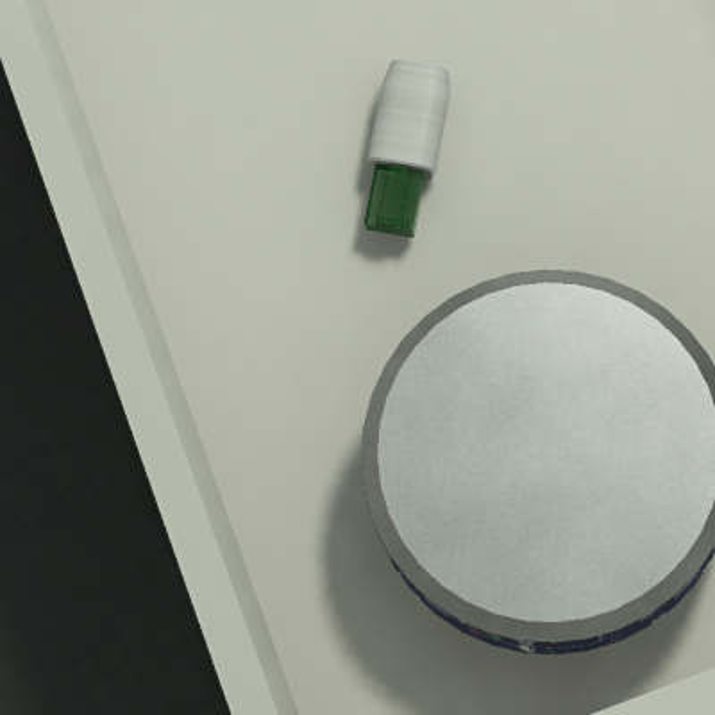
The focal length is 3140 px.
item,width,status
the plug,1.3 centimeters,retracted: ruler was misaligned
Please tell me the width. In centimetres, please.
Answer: 1.6 centimeters
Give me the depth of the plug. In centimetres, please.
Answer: 74 centimeters
